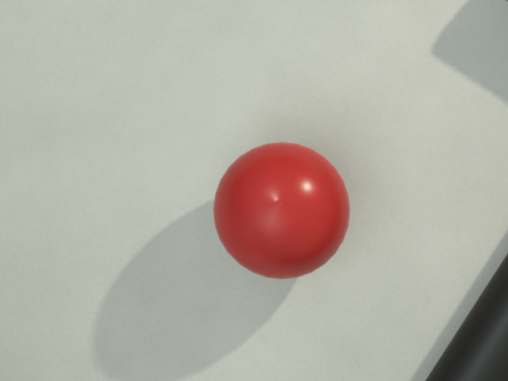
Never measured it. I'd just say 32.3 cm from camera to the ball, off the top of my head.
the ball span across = 3.8 cm
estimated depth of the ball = 40.6 cm
